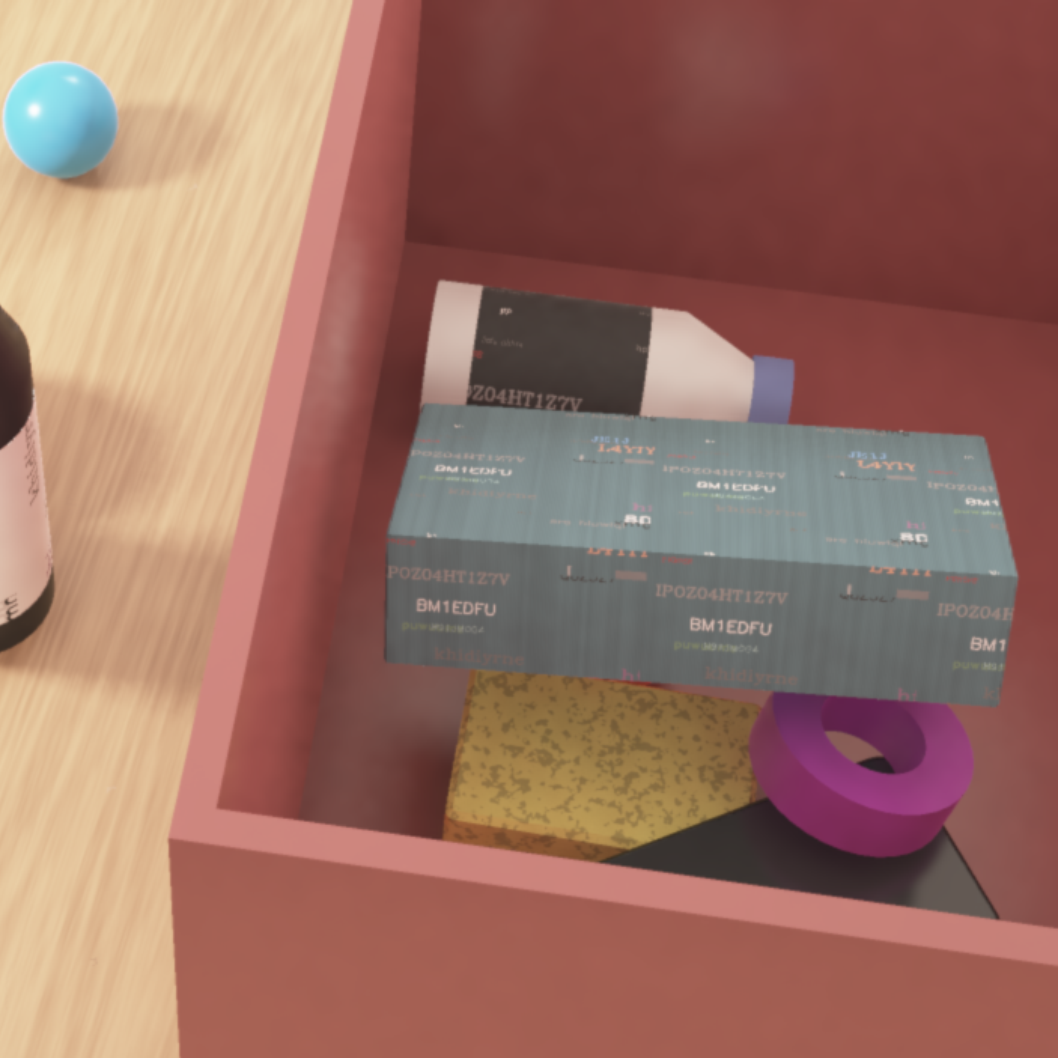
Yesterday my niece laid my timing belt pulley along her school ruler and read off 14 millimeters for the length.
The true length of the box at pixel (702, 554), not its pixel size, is 166 millimeters.
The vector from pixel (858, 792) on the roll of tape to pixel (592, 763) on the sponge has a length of 86 millimeters.
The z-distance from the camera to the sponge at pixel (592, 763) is 728 millimeters.
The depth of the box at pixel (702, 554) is 646 millimeters.
